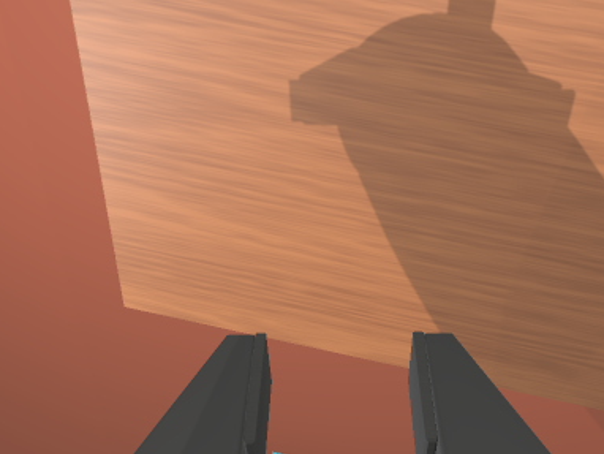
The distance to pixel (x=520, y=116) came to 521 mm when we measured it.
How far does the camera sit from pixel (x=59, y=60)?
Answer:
1585 mm.
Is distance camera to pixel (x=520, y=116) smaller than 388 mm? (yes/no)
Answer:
No.
